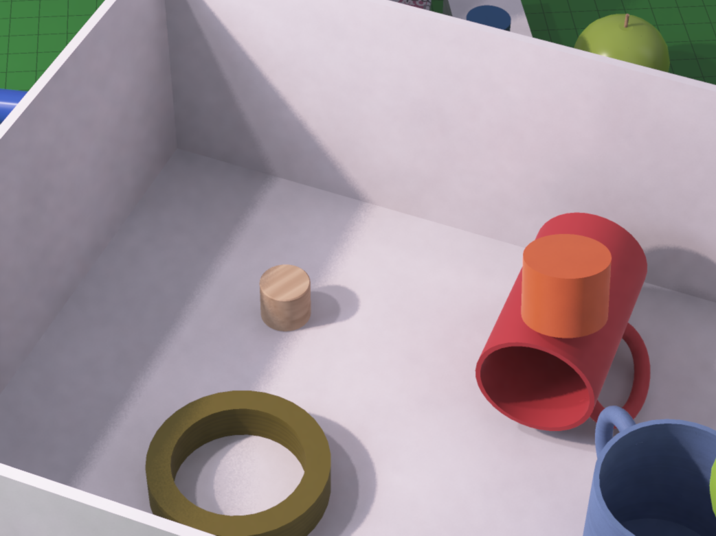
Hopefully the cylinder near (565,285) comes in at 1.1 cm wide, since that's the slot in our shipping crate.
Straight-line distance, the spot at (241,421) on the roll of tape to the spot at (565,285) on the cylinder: 21.3 cm.
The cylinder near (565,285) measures 4.7 cm across.
